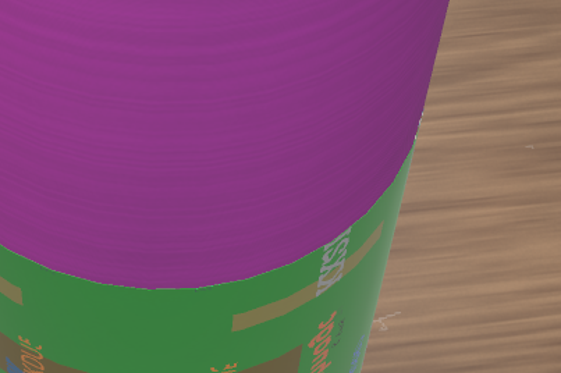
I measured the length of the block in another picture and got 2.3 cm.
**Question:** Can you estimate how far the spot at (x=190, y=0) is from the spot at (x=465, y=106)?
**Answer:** That's roughly 28.2 cm.

